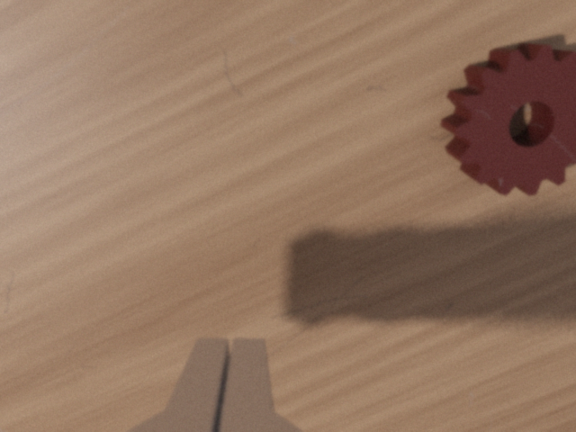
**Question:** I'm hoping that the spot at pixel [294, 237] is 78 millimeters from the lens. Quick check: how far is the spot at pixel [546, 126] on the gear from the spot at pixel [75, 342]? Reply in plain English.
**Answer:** Going straight from the spot at pixel [546, 126] on the gear to the spot at pixel [75, 342] covers 104 millimeters.

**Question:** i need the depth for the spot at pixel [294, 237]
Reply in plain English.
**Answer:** The camera sees the spot at pixel [294, 237] at a depth of 105 millimeters.

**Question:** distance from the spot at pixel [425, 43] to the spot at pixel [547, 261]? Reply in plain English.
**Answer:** Going straight from the spot at pixel [425, 43] to the spot at pixel [547, 261] covers 54 millimeters.

